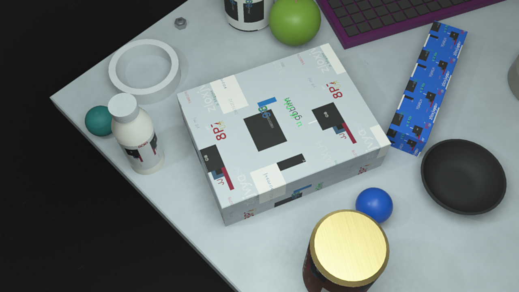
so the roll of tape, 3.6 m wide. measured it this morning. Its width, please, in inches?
I think there's been a mix-up: it looks like 3.6 inches, not 3.6 m.
